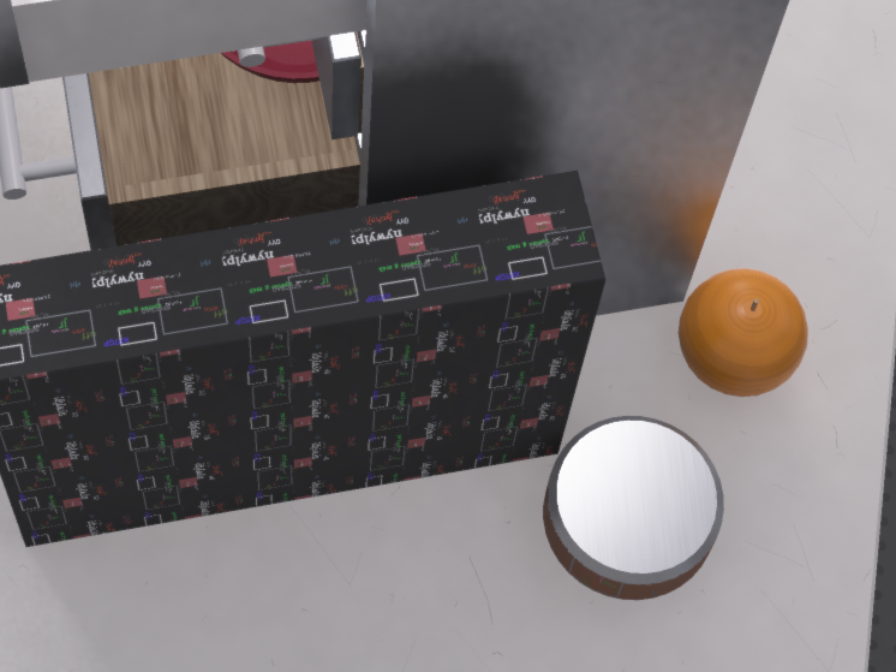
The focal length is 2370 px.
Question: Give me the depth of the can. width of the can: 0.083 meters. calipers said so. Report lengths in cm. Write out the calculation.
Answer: Real size = 8.3 cm (as stated)
Opposite edges: (549, 480), (716, 535)
Size in pixels = √((716 - 549)² + (535 - 480)²) = 176 px
Depth = focal length · real size / size in pixels = 2370 · 8.3 / 176 = 111.8 cm
